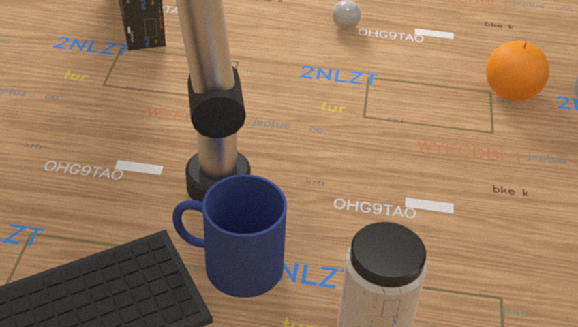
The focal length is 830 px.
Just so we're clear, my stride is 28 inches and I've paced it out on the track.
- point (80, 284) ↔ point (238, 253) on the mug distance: 6.8 inches.
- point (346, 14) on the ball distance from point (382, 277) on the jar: 21.9 inches.
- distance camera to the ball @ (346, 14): 46.9 inches.
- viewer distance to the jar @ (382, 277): 29 inches.
